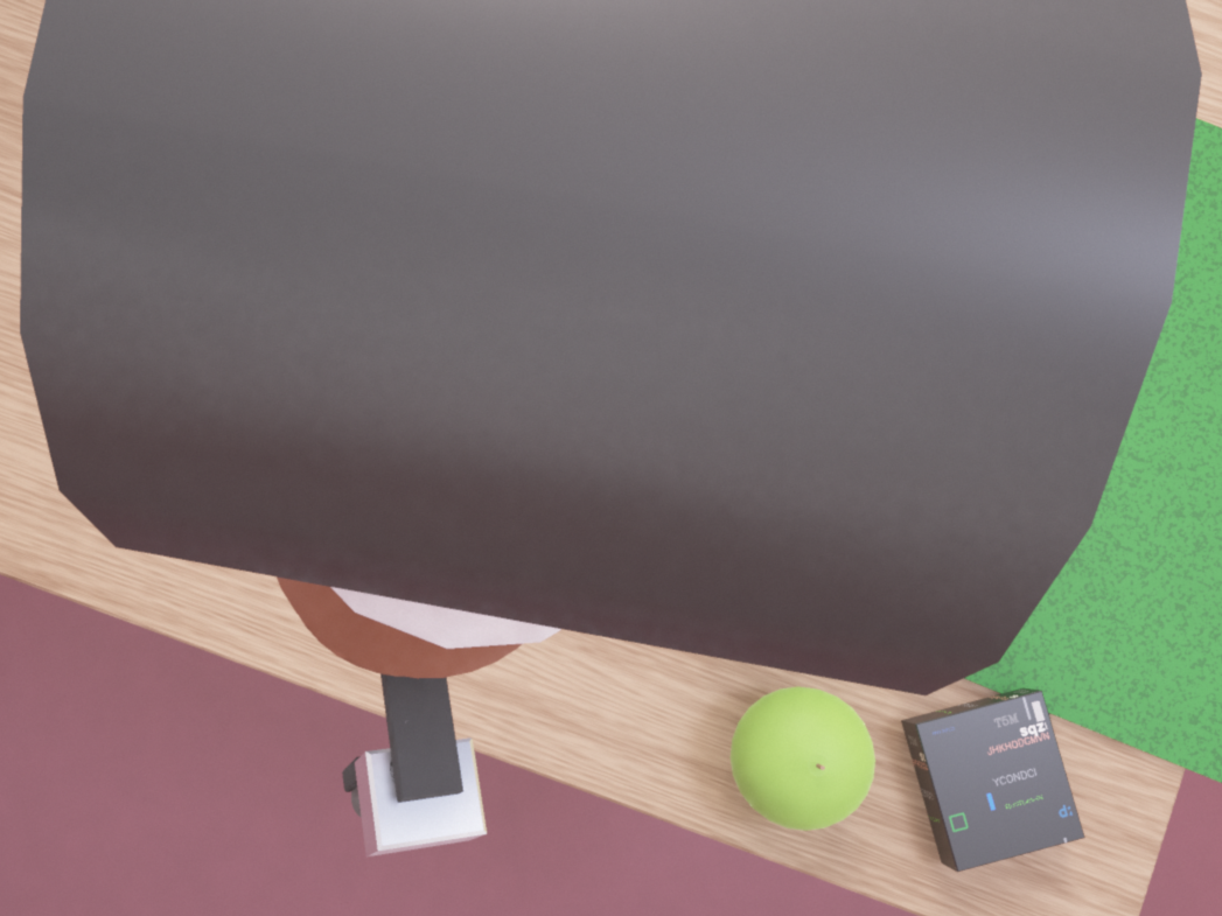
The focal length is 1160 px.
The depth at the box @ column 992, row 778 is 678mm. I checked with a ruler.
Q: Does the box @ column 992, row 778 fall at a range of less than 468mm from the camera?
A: No.
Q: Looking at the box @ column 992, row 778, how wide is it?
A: About 82mm.
